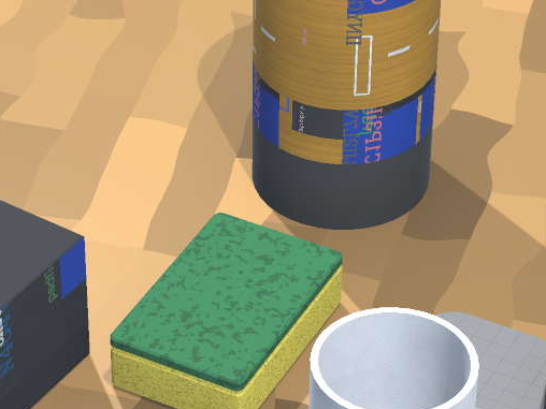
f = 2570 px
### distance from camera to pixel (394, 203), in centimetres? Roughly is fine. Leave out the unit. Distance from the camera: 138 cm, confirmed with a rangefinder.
138

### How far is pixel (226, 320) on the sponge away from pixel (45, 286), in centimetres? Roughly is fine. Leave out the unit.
9

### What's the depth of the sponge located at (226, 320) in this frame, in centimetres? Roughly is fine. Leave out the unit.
127

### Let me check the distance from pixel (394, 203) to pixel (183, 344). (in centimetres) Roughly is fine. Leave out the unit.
18

